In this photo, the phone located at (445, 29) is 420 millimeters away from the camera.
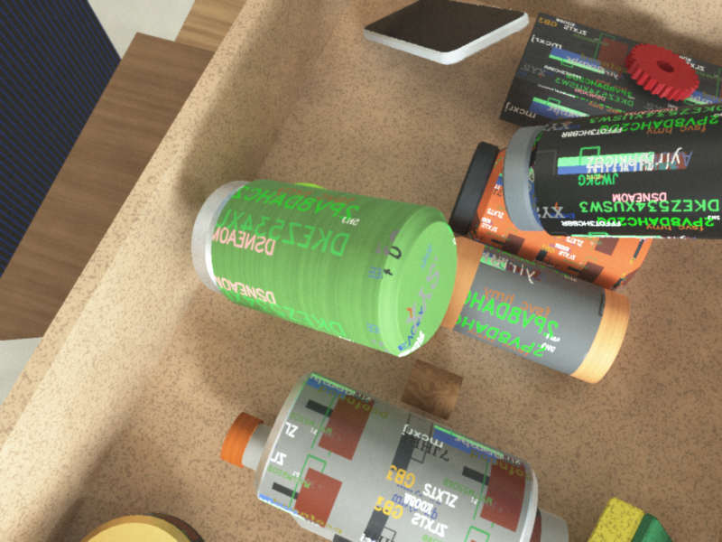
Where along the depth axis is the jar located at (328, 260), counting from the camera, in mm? 260
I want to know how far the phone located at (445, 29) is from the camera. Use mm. 420
